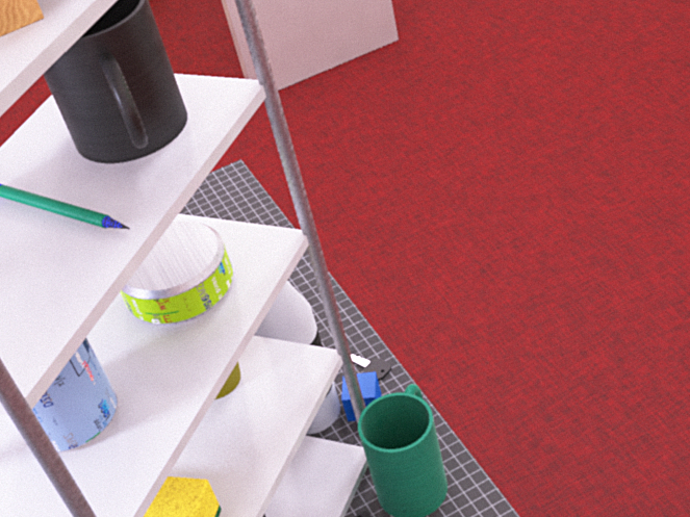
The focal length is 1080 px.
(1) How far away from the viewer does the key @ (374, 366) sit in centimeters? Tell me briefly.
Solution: Roughly 112.8cm.
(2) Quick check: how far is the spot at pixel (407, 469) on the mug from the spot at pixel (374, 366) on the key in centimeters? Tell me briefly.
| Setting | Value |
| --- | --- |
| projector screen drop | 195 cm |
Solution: Just about 20.9cm.
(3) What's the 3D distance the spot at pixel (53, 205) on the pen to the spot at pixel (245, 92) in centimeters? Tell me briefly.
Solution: Around 15.8cm.
